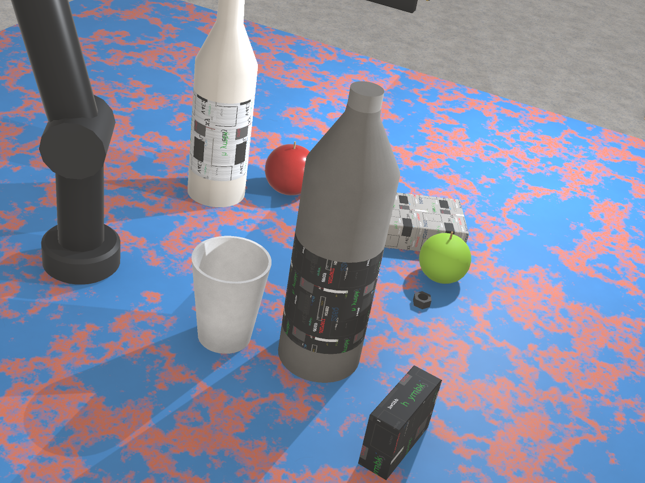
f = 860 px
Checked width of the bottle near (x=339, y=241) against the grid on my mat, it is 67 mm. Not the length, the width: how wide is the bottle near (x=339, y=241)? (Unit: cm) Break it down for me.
Physical size ≈ 6.7 cm (your figure)
No estimate is needed, so the answer is 6.7 cm.
